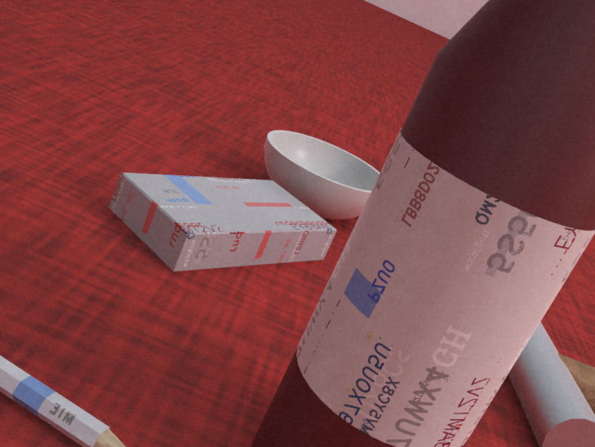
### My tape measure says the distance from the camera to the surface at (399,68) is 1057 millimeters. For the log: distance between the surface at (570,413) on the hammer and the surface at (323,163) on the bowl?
193 millimeters.

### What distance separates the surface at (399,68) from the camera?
1057 millimeters.

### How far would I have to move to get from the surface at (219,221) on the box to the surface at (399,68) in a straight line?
858 millimeters.

